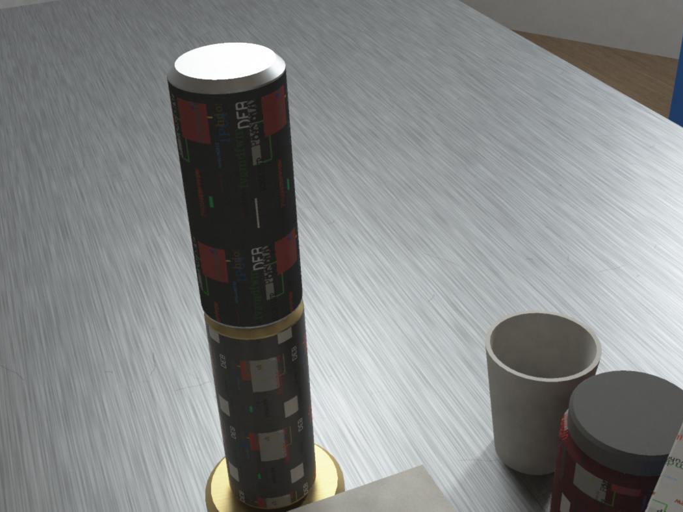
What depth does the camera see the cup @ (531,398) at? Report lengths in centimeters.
54.7 cm.
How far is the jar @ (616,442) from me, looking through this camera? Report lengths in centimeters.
47.5 cm.
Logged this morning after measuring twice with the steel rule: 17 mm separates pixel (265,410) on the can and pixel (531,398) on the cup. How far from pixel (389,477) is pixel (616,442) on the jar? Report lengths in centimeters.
12.6 cm.
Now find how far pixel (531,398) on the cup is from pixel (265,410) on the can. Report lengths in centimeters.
About 16.8 cm, going by the photo. Is 17 mm a typo?
